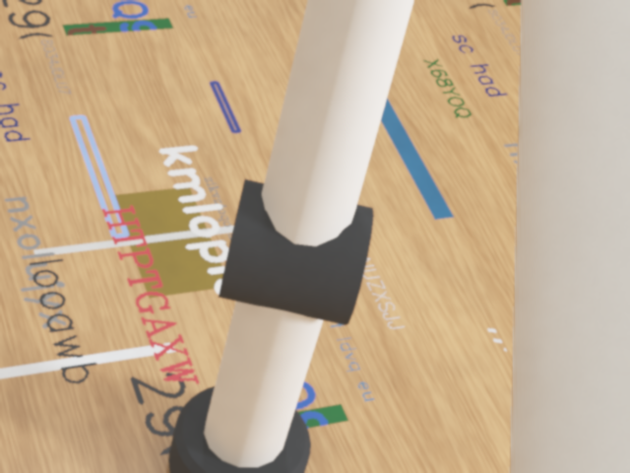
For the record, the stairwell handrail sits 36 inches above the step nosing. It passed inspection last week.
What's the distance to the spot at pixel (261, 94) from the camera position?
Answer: 43.3 inches.
